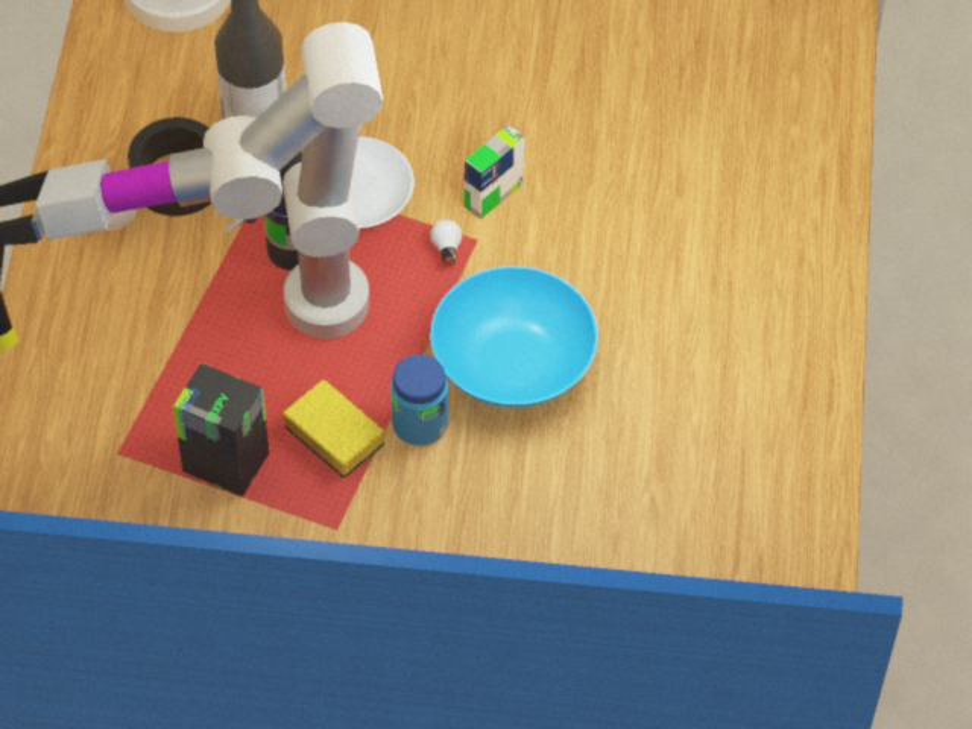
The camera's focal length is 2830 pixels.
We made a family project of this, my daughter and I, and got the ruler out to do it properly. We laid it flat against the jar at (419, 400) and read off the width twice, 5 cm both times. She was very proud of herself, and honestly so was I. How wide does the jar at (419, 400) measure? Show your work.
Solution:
True size ≈ 5.0 cm (as stated)
There's nothing to calculate: the width is 5.0 cm.
